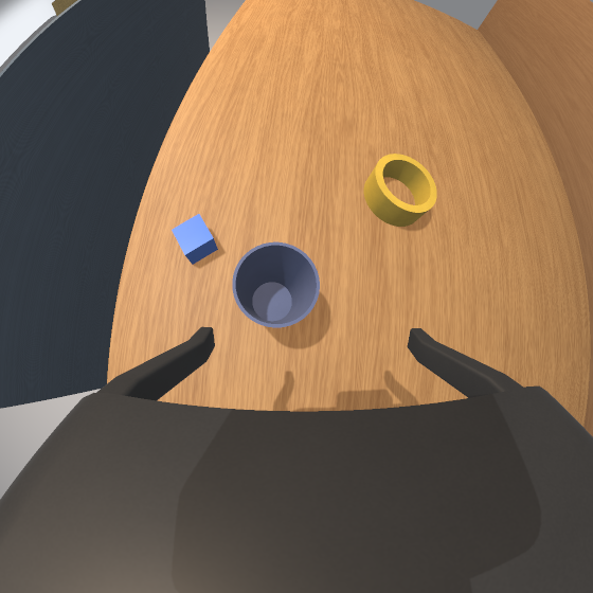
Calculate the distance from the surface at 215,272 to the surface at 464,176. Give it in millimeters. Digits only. 466
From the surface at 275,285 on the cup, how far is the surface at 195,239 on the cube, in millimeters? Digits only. 111
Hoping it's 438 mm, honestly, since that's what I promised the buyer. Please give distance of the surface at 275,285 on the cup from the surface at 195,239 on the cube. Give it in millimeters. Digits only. 111
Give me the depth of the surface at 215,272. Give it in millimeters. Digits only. 337
